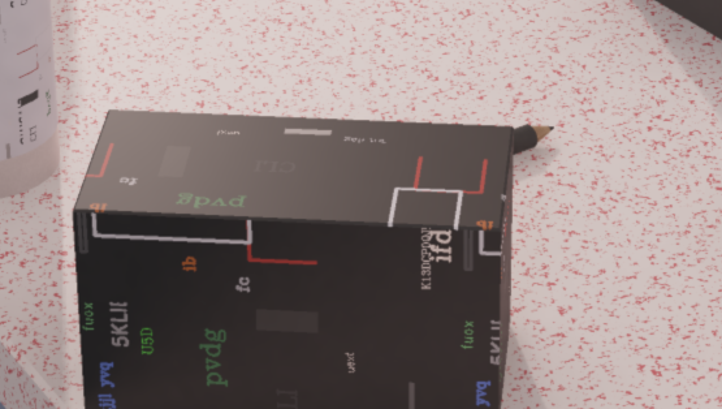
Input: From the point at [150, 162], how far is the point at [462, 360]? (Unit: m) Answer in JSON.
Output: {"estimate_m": 0.113}
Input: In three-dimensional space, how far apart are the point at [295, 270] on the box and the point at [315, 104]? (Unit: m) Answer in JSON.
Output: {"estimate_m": 0.213}
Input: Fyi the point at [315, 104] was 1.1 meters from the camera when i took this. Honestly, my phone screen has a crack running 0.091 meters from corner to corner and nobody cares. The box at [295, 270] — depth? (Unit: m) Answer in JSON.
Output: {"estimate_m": 0.902}
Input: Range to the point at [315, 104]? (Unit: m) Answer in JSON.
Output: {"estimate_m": 1.1}
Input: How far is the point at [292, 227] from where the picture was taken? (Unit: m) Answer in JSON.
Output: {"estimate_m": 0.895}
